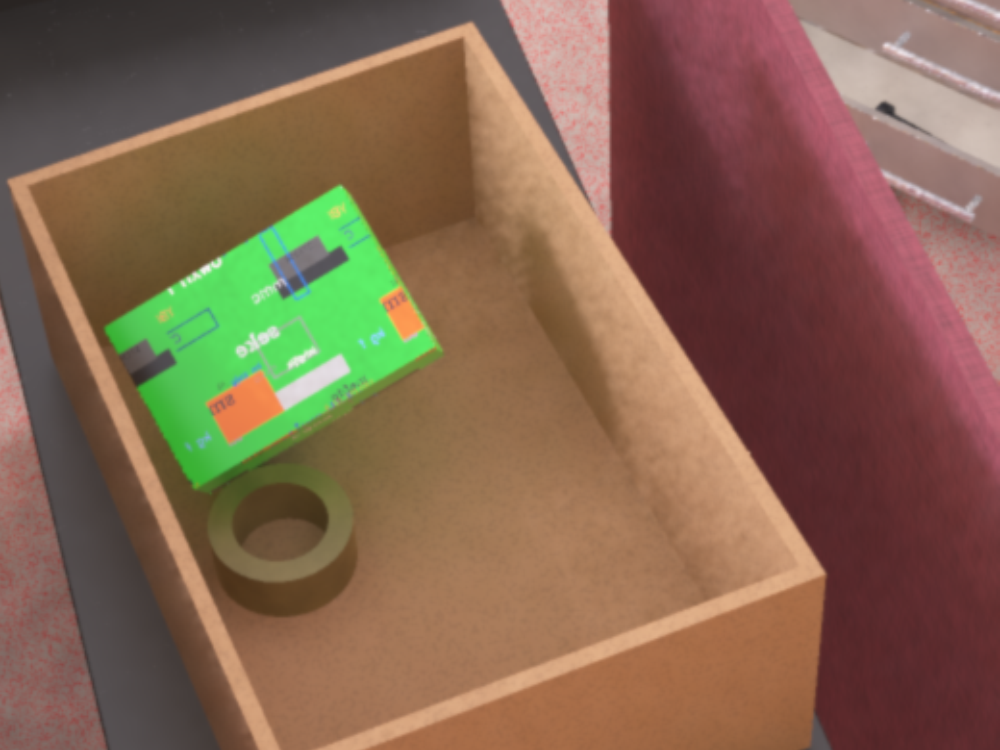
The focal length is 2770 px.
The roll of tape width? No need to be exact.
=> 11 cm
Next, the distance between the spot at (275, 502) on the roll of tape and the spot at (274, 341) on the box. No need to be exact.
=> 15 cm
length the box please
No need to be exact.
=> 22 cm
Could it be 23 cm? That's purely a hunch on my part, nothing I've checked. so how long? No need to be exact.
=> 22 cm
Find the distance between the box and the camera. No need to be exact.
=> 214 cm
